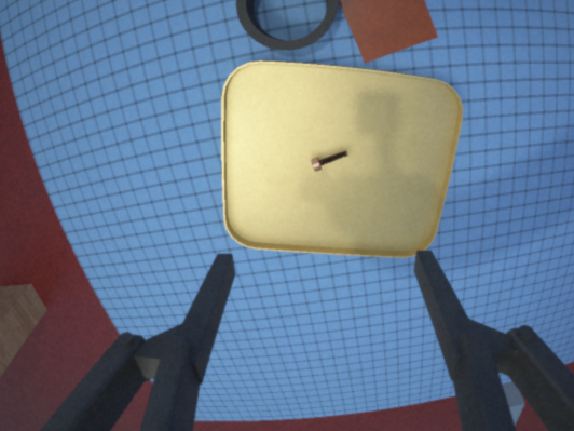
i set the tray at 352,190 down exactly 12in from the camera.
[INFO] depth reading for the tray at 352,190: 12in
